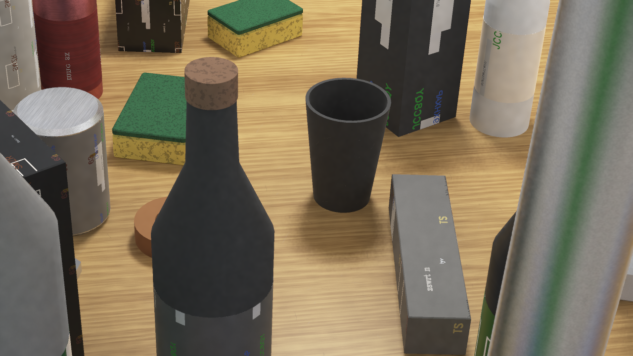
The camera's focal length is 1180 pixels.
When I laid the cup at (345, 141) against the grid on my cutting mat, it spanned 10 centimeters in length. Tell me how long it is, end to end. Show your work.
Real size: about 10.0 cm (your figure)
Answer: 10.0 cm
